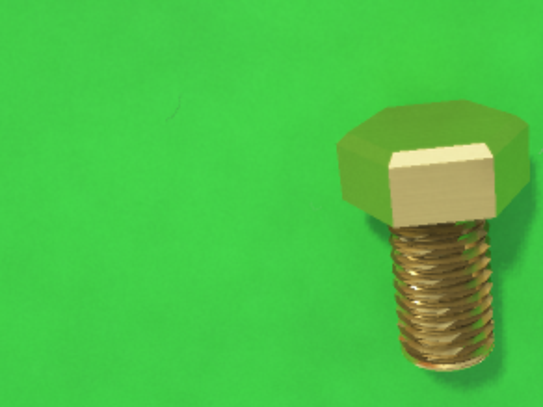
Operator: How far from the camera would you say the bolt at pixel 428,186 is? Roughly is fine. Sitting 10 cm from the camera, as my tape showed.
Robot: 10 cm
